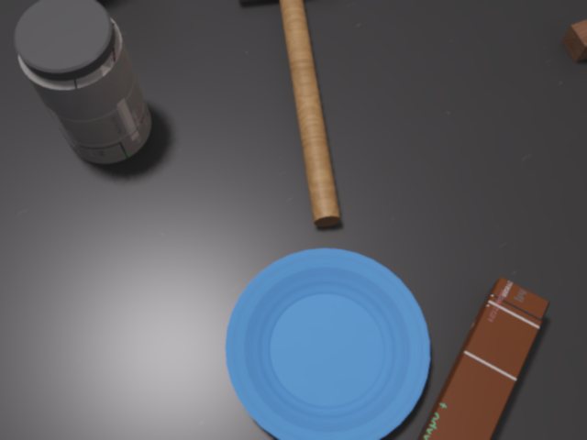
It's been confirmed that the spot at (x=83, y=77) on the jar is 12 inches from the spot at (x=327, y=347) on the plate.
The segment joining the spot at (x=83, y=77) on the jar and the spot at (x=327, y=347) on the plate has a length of 12 inches.
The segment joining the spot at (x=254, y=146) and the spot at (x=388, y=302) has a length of 8 inches.
